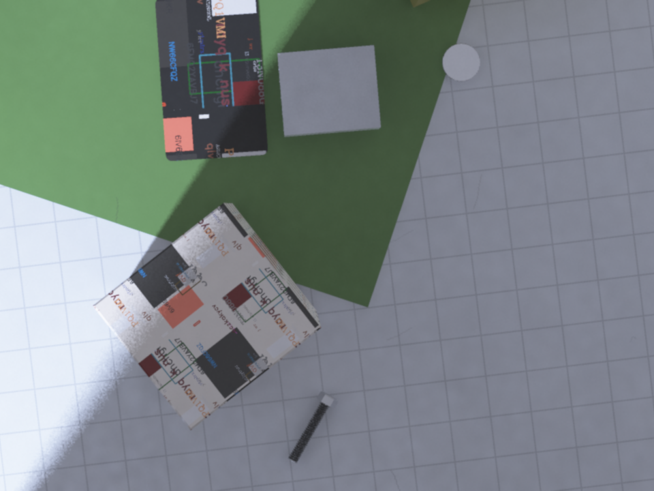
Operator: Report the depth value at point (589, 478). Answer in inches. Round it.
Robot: The depth is 53 inches.
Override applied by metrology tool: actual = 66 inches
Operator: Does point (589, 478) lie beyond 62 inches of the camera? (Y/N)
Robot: Y
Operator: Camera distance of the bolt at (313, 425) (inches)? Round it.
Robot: It's 66 inches away.
